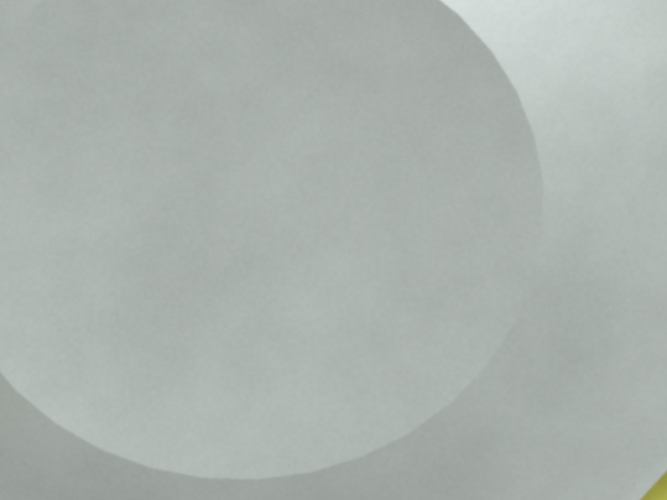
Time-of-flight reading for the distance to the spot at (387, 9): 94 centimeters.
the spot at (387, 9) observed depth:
94 centimeters.
